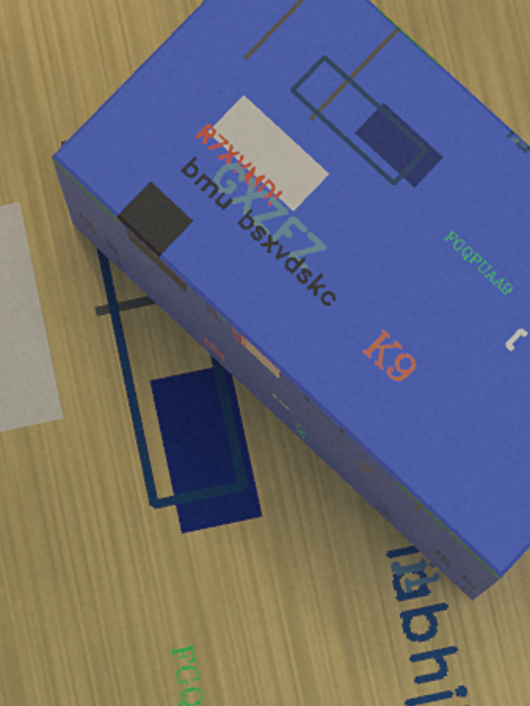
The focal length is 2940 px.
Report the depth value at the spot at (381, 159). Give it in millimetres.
595
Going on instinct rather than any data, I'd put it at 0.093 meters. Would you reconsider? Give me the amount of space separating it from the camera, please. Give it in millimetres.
595
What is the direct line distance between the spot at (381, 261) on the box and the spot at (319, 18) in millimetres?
52
